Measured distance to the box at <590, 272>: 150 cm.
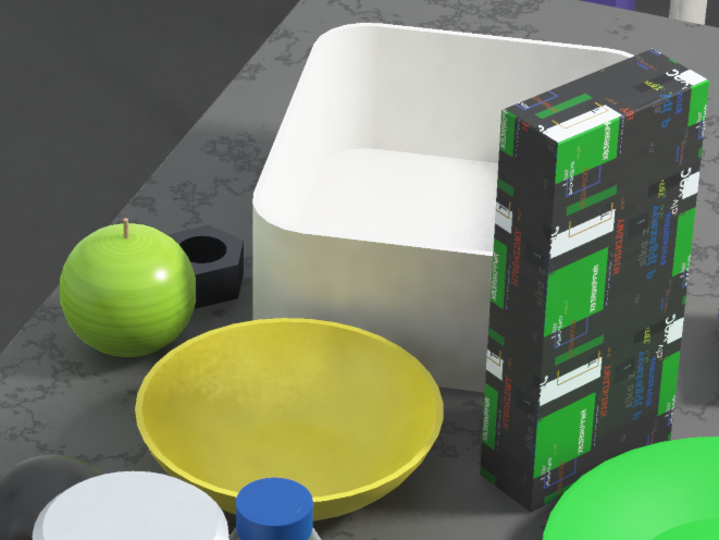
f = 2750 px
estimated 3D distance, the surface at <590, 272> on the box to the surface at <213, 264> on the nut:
31 cm.
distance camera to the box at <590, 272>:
150 cm.
